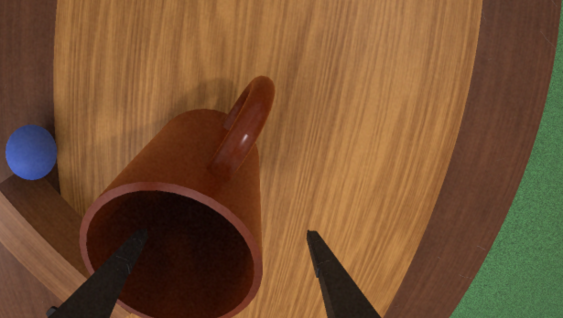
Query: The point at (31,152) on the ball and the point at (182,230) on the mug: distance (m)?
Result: 0.11 m
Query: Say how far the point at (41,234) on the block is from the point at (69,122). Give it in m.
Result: 0.08 m
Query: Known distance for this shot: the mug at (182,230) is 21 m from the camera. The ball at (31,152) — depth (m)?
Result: 0.159 m
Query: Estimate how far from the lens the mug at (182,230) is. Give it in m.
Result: It looks closer to 0.181 m, so I'd double-check that 21 m.
